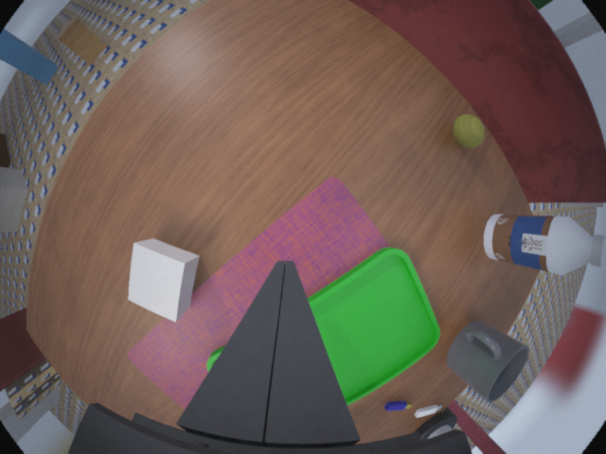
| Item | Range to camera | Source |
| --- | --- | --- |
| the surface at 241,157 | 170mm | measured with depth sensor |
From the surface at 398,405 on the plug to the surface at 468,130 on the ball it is 314mm.
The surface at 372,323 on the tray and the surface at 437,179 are 152mm apart.
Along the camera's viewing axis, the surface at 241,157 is 170mm out.
